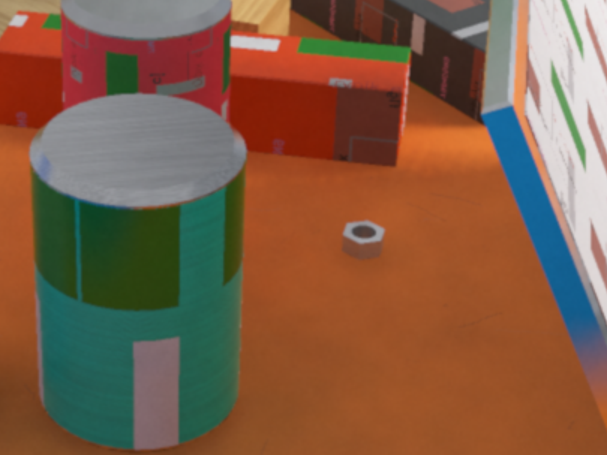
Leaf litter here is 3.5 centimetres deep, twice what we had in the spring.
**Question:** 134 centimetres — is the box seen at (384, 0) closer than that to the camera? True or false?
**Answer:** True

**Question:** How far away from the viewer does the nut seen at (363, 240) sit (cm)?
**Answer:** 72.4

